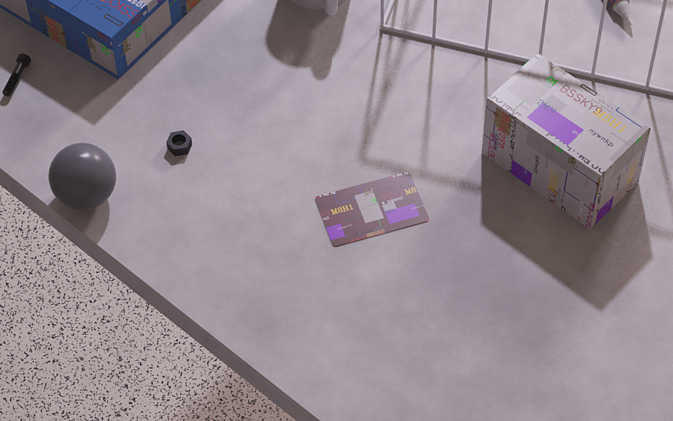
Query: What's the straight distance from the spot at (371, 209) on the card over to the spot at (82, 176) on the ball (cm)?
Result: 24 centimetres
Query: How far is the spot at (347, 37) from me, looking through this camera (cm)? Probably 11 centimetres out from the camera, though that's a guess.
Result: 158 centimetres
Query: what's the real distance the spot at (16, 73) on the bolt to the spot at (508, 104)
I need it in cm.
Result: 45 centimetres
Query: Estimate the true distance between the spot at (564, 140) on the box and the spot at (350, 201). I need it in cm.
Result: 19 centimetres
